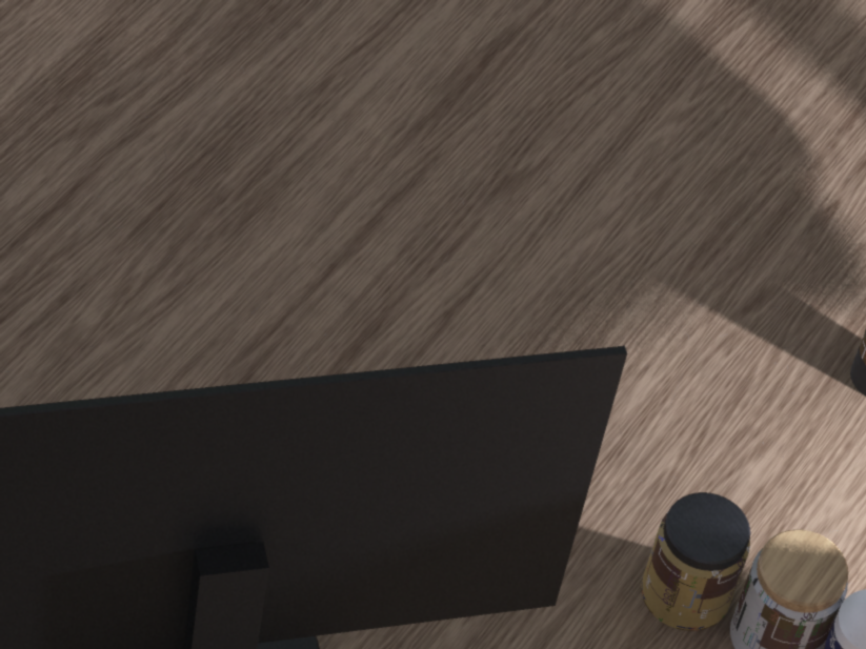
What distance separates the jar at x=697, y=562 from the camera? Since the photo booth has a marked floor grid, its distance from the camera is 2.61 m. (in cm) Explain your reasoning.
Distance ≈ 261.0 cm (your figure)
No estimate is needed, so the answer is 261.0 cm.
